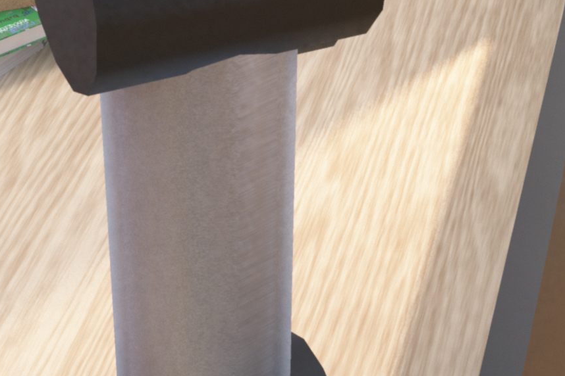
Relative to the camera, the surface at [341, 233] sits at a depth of 119 centimetres.
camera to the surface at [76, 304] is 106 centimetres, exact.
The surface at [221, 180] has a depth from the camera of 67 centimetres.
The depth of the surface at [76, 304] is 106 centimetres.
